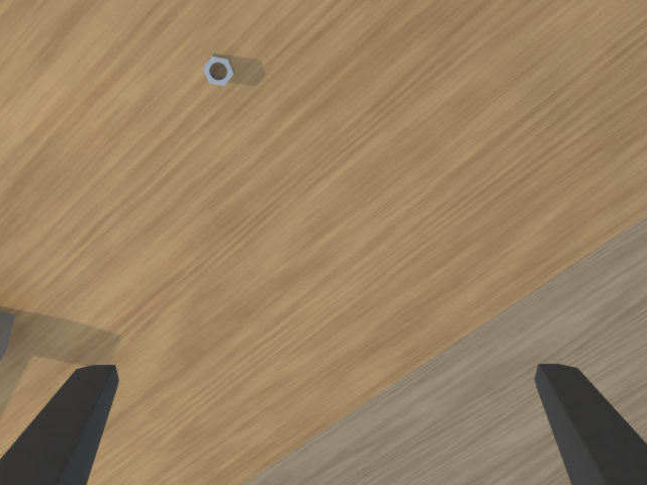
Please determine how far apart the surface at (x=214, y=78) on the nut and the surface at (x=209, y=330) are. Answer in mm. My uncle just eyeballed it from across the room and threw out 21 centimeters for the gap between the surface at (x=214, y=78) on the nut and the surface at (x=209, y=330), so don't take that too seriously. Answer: About 157 millimetres.
